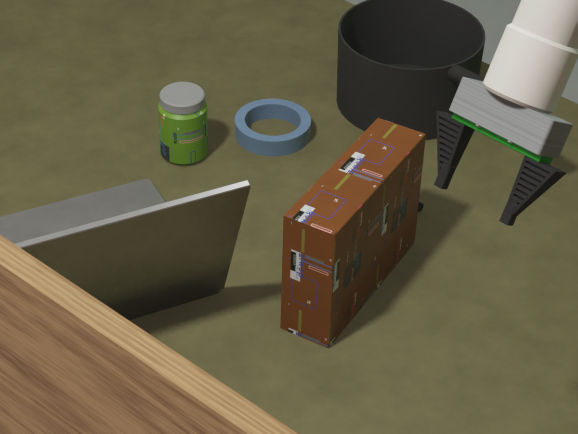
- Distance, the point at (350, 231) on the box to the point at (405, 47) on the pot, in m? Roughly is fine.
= 0.6
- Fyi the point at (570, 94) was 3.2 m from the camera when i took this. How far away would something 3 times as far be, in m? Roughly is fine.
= 9.6
